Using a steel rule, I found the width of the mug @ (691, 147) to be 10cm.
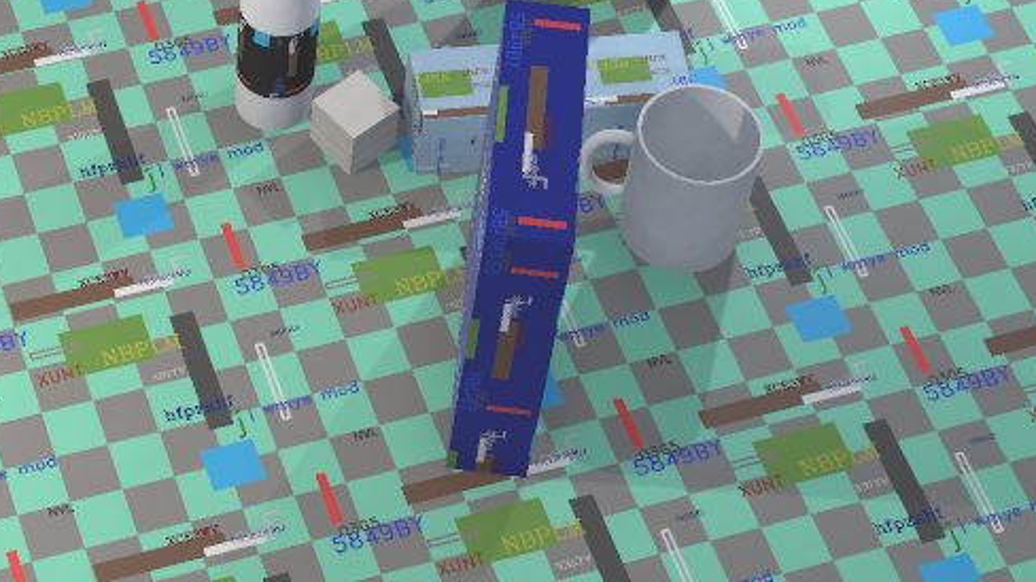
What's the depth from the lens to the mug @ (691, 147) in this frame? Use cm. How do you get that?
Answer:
True size: about 10.0 cm, as given
Opposite edges: (618, 224), (761, 129)
Size in pixels = sqrt((761 - 618)^2 + (224 - 129)^2) = 172 px
Focal length: about 3100 px
Distance = focal length * true size / size in pixels = 3100 * 10.0 / 172 = 180.2 cm
